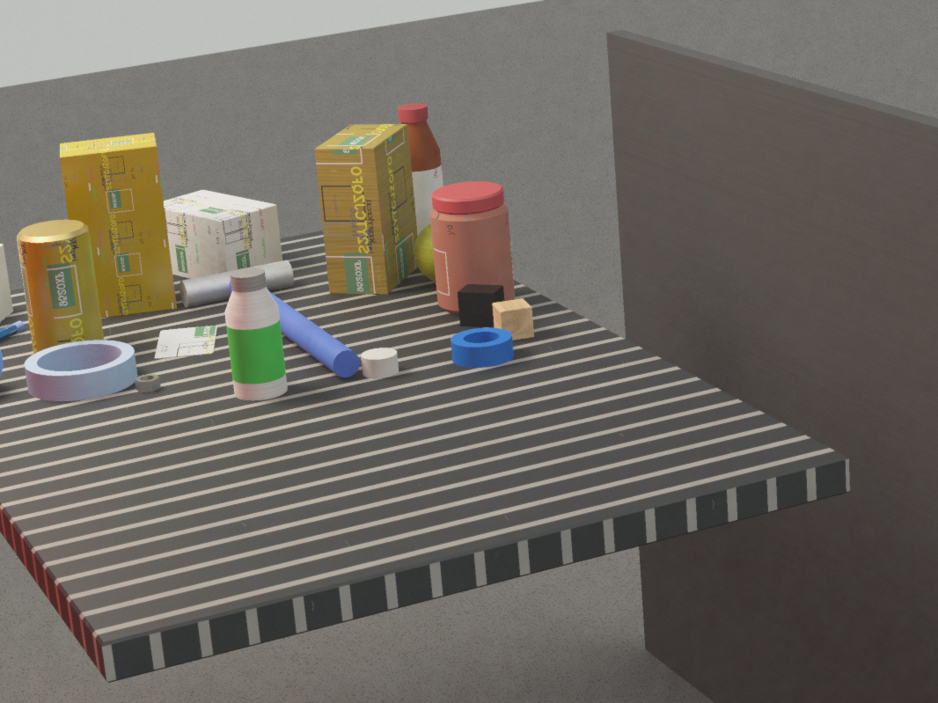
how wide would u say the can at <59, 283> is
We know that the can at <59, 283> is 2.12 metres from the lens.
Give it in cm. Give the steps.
Distance ≈ 212.0 cm (from the question)
Opposite edges: (24, 290), (95, 279)
Size in the image = √((95 - 24)² + (290 - 279)²) = 72 px
Focal length ≈ 2320 px
Real size = distance × size in the image / focal length = 212.0 × 72 / 2320 = 6.6 cm
